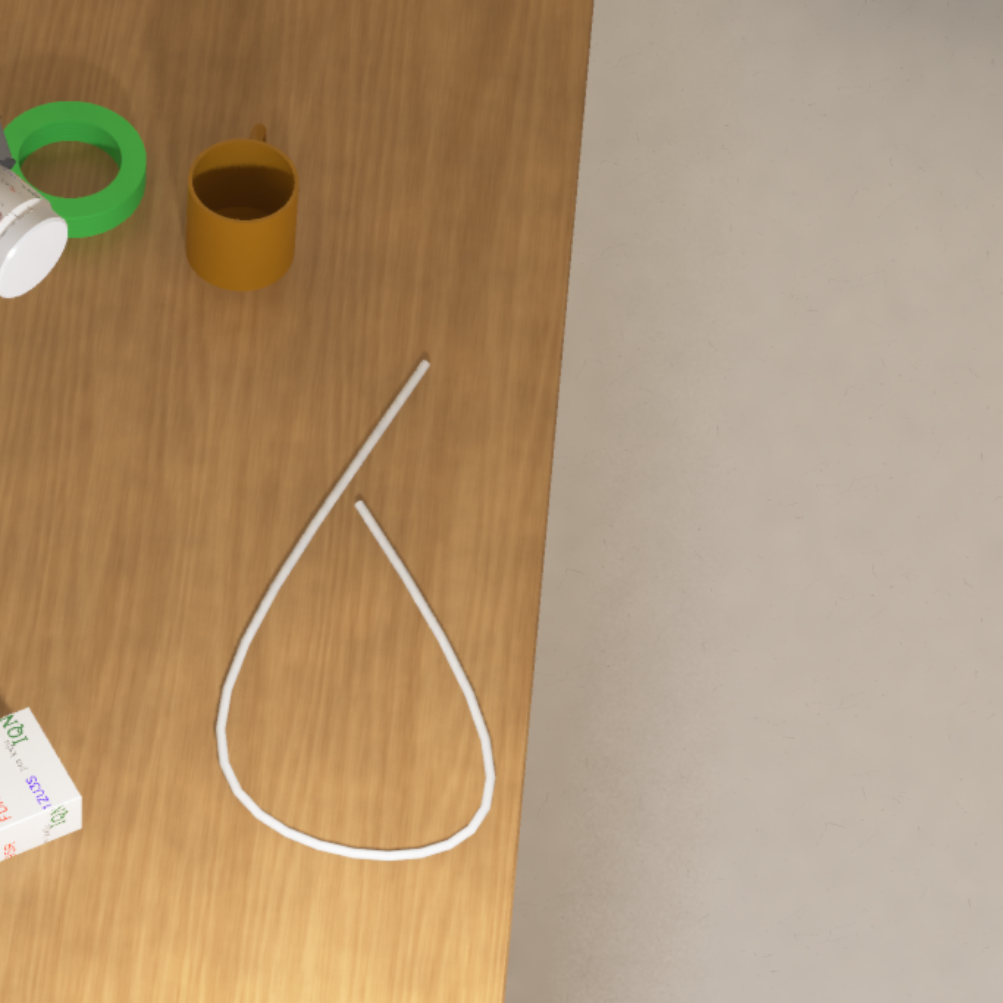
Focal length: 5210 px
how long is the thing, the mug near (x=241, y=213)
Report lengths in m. 0.11m.
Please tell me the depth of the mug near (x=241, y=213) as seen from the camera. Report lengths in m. 3.82m.
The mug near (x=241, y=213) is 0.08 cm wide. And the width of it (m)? I think there's been a mix-up: it looks like 0.08m, not 0.08 cm.
